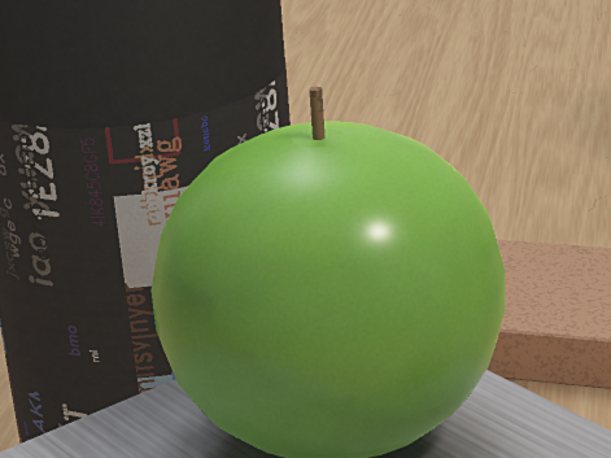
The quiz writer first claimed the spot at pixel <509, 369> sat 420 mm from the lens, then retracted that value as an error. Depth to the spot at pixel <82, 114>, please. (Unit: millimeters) 389 mm
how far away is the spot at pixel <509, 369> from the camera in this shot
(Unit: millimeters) 571 mm
